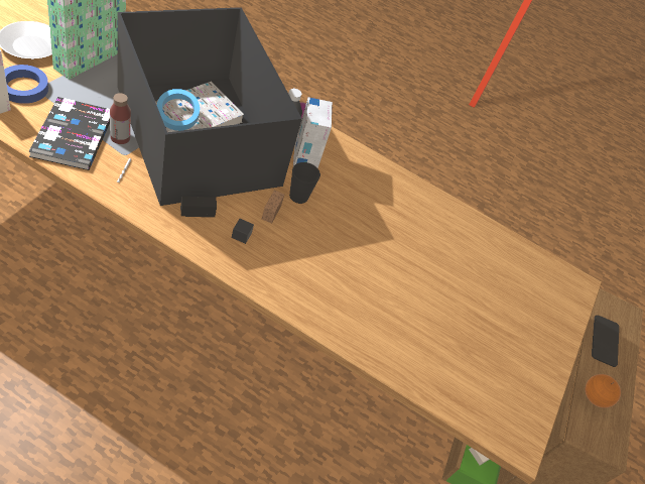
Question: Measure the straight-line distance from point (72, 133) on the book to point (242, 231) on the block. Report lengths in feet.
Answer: 1.5

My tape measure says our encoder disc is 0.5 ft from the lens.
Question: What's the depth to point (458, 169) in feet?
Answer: 10.1

